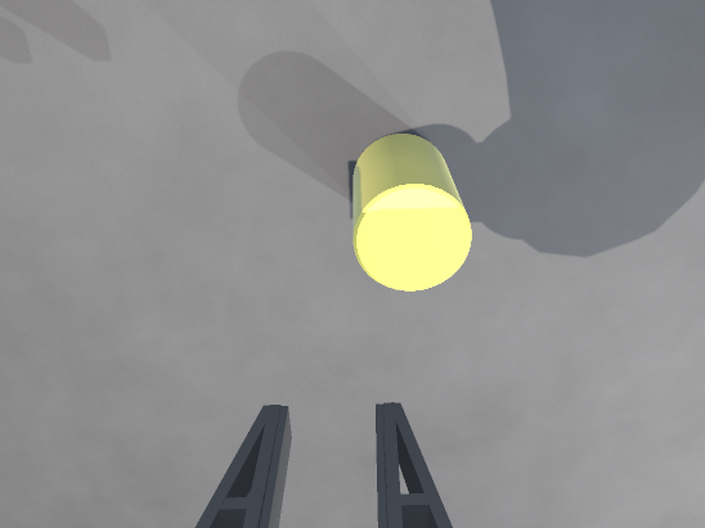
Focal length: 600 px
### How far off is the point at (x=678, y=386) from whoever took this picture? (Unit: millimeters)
301 mm

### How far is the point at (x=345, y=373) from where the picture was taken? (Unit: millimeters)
297 mm

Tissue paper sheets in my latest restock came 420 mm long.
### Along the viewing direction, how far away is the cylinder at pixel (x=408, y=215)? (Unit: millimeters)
193 mm

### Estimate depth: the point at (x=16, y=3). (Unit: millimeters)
219 mm

